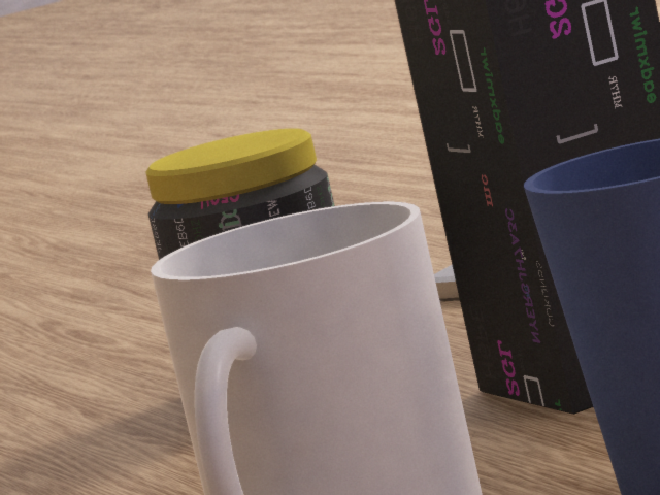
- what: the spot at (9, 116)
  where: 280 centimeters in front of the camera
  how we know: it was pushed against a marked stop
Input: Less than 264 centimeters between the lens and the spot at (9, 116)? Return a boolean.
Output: false
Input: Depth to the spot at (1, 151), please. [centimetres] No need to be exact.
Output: 252 centimeters
